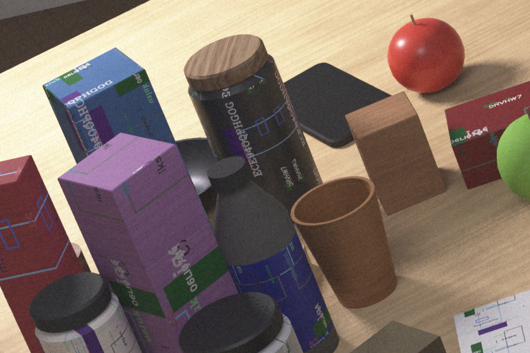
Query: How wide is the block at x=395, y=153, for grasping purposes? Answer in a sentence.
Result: The block at x=395, y=153 has a width of 5 cm.
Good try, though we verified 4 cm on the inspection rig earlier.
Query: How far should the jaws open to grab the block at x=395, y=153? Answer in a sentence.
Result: The block at x=395, y=153 measures 4 cm across.
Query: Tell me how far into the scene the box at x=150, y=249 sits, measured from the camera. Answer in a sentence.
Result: The depth at the box at x=150, y=249 is 159 cm.
